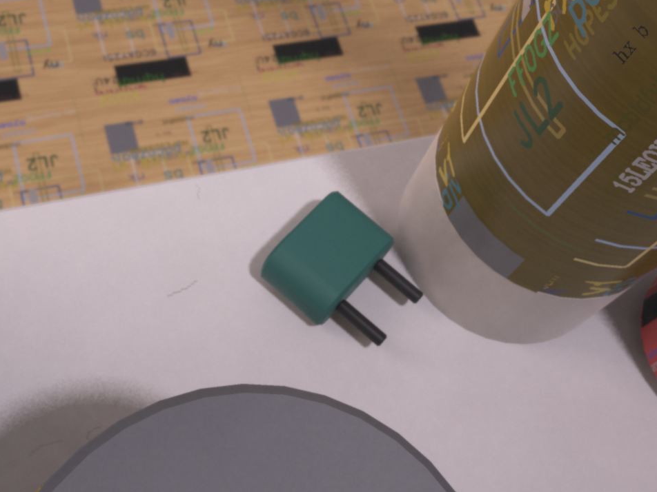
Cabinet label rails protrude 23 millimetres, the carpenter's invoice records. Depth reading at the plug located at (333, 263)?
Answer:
roughly 269 millimetres
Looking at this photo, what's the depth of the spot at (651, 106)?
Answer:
roughly 180 millimetres
